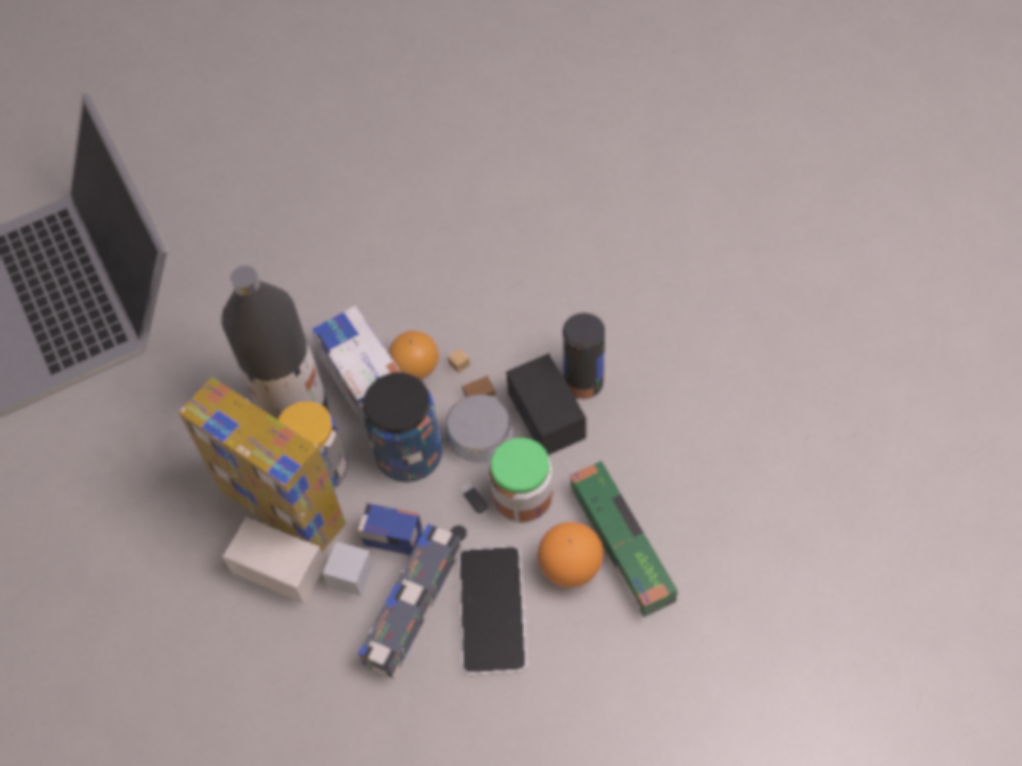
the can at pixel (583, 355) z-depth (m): 1.6
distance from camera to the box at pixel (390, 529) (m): 1.6
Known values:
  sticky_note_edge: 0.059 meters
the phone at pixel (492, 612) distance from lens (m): 1.6
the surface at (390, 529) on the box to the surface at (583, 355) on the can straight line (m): 0.3
